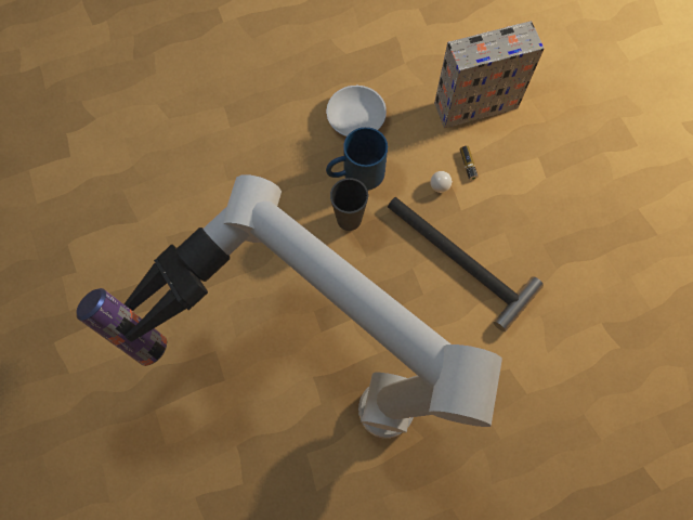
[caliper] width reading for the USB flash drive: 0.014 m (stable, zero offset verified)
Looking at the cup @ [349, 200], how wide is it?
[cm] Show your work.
Depth ≈ 123.1 cm
Edge pixels: (332, 204), (366, 204)
Span in the image = 366 - 332 = 34 px
Focal length ≈ 680 px
Actual span = depth × span in the image / focal length = 123.1 × 34 / 680 = 6.2 cm
